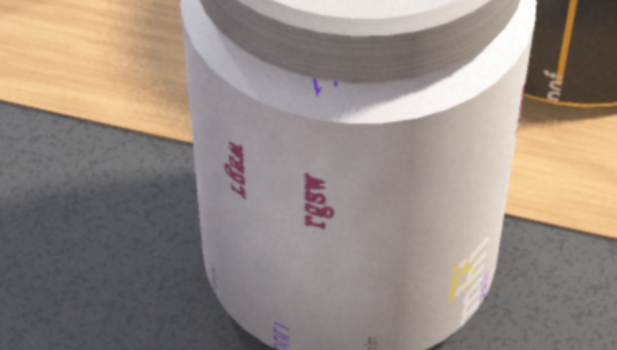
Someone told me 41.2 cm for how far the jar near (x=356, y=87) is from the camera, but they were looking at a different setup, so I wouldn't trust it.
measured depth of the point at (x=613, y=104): 35.5 cm
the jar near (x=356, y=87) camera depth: 24.7 cm
